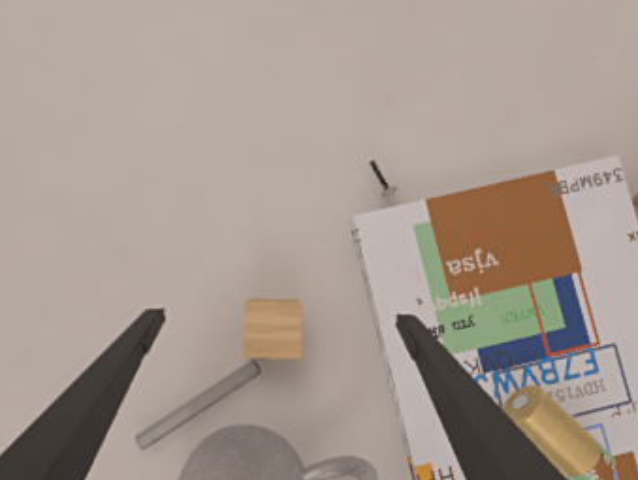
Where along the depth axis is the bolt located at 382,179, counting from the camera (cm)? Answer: The bolt located at 382,179 has a depth from the camera of 27 centimetres.
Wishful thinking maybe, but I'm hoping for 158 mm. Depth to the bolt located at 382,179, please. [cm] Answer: The camera is separated from the bolt located at 382,179 by 27 centimetres.
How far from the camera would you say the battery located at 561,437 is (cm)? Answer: The distance between the lens and the battery located at 561,437 is 23.3 centimetres.
